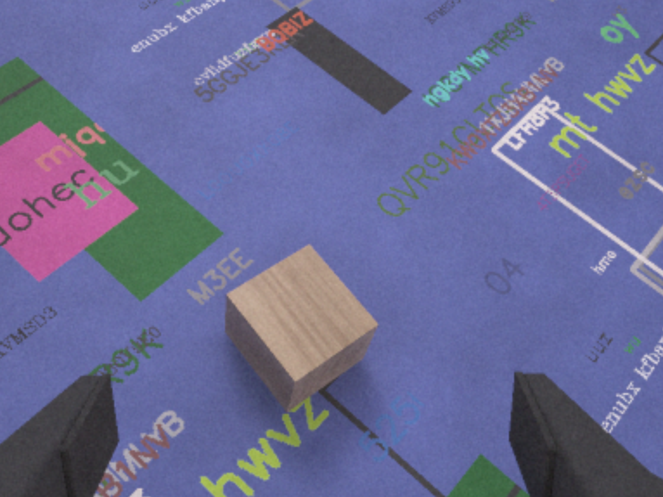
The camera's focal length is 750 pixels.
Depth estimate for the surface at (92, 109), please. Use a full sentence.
In camera coordinates, the surface at (92, 109) has a depth of 362 millimeters.

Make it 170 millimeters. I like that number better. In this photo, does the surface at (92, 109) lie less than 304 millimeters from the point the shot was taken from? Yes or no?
No.

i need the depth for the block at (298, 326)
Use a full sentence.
Seen from the camera, the block at (298, 326) lies at a depth of 280 millimeters.

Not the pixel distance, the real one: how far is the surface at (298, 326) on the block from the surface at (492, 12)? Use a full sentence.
The distance from the surface at (298, 326) on the block to the surface at (492, 12) is 253 millimeters.

